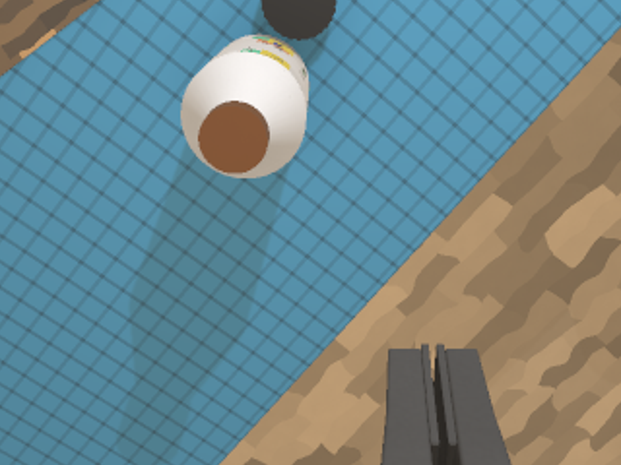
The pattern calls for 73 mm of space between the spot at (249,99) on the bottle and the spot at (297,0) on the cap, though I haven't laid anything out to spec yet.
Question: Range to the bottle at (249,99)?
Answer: 341 mm

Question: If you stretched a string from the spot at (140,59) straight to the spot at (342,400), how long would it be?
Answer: 1118 mm

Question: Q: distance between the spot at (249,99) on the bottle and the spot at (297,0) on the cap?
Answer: 122 mm

